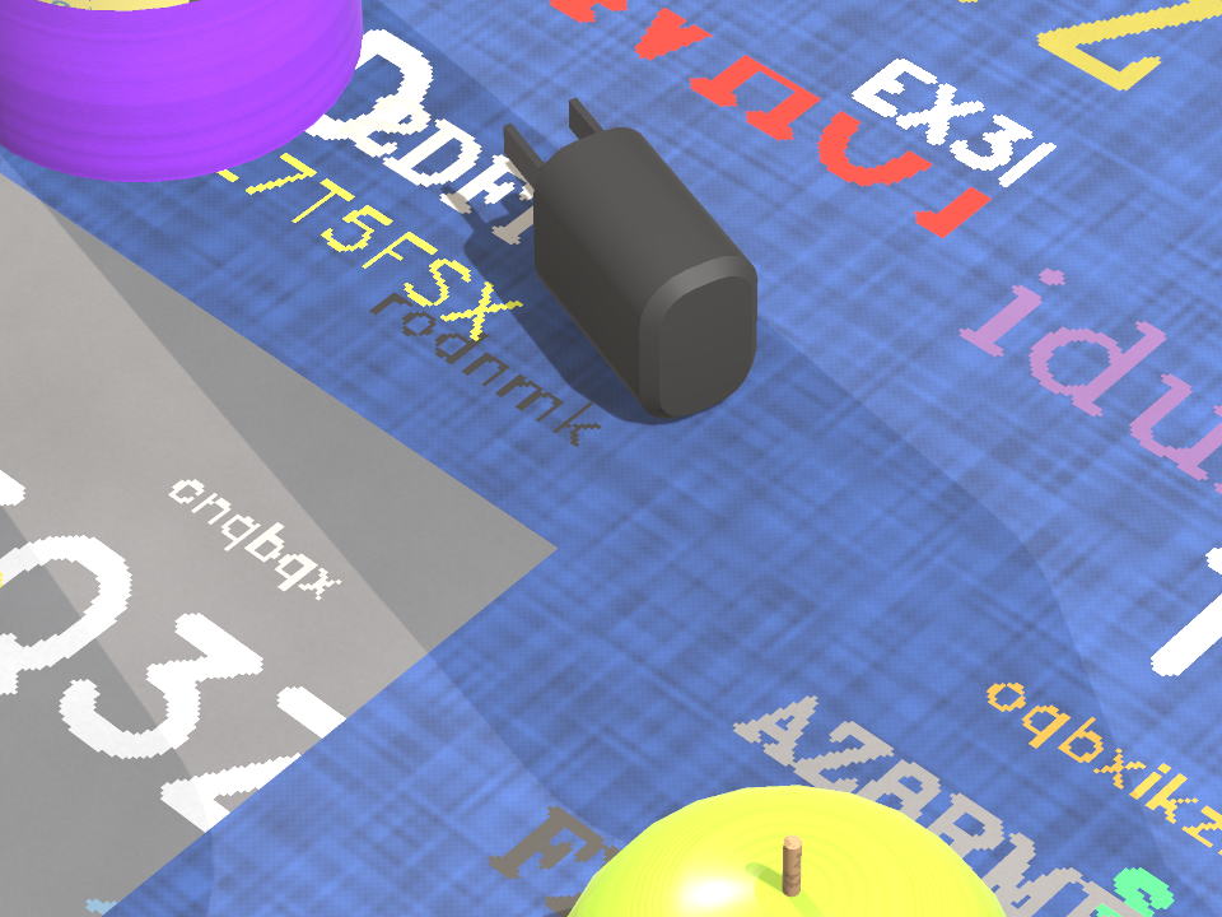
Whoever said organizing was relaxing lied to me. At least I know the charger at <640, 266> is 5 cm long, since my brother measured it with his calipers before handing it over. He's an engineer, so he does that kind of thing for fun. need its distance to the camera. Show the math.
Real size = 5.0 cm (your figure)
Opposite edges: (552, 155), (738, 386)
Size in the image = √((738 - 552)² + (386 - 155)²) = 297 px
Focal length ≈ 4760 px
Distance from the camera = focal length · real size / size in the image = 4760 · 5.0 / 297 = 80.1 cm
